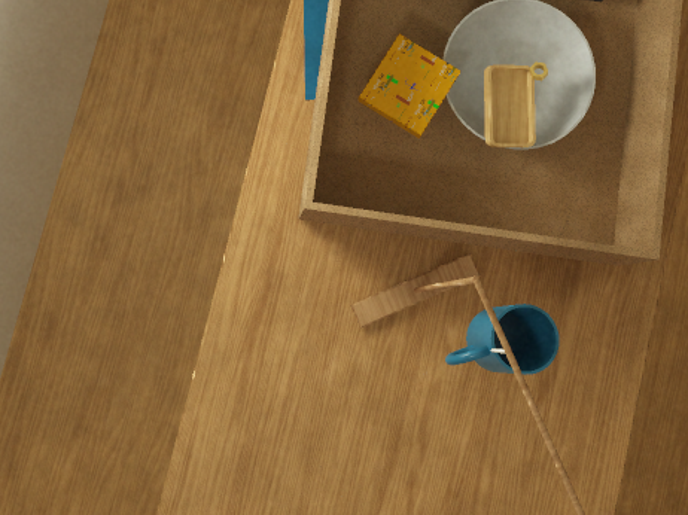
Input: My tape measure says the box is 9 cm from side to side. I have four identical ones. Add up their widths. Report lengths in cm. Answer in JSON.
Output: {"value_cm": 36}
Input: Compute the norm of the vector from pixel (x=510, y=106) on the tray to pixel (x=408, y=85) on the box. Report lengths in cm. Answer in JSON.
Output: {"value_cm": 13}
